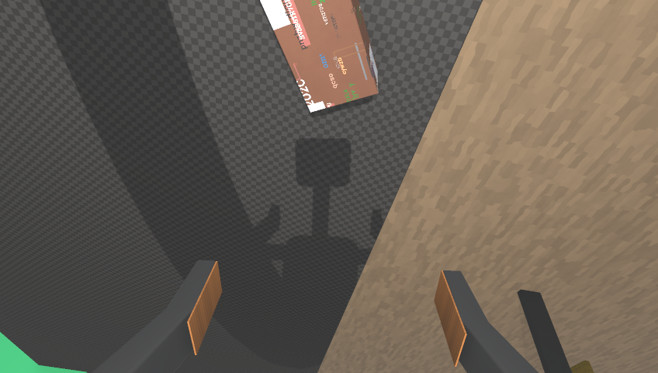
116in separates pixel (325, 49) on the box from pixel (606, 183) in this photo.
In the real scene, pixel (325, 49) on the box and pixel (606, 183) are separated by 116in, point to point.
